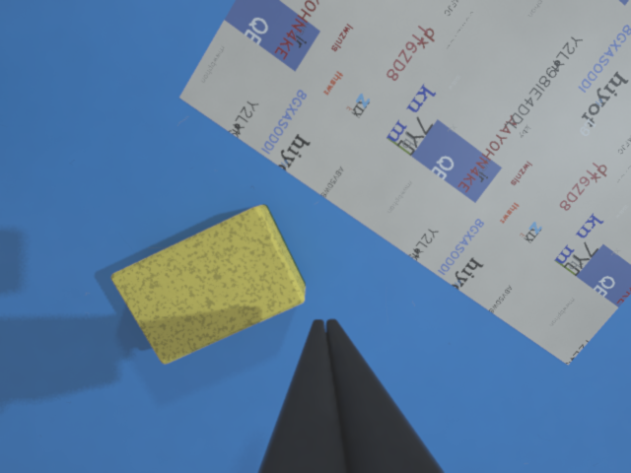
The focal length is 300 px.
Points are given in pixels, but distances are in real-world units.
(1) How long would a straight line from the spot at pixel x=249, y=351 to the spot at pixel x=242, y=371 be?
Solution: 1.6 centimetres
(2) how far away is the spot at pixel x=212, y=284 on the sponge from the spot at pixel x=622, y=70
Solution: 25.9 centimetres
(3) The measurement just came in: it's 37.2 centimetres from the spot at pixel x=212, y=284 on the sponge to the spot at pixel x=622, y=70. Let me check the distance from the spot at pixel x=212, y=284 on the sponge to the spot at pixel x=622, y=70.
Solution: 37.2 centimetres
